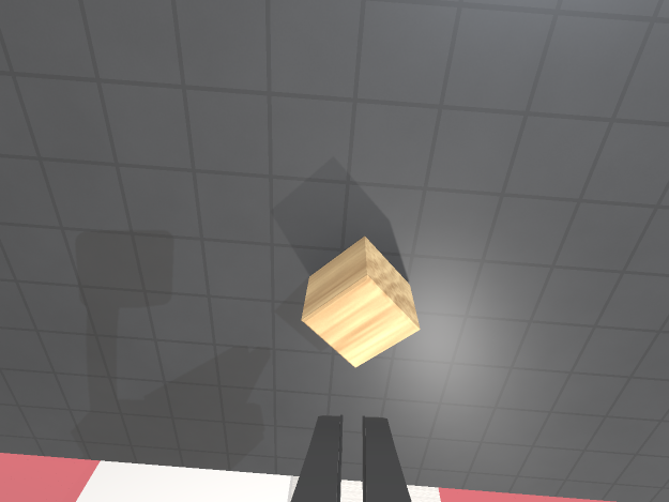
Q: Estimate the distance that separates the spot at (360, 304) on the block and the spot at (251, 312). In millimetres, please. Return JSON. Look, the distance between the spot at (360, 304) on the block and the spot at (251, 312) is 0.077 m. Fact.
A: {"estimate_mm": 77}
